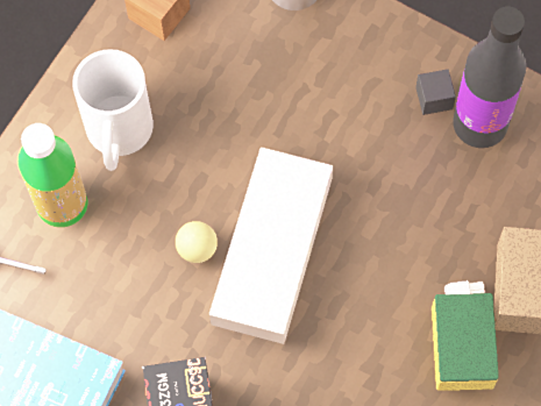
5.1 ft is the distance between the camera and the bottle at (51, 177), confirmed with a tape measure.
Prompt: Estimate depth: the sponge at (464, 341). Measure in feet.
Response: 5.2

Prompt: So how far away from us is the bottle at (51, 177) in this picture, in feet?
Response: 5.1

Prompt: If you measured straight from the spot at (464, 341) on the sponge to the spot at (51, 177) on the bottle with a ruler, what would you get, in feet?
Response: 1.4

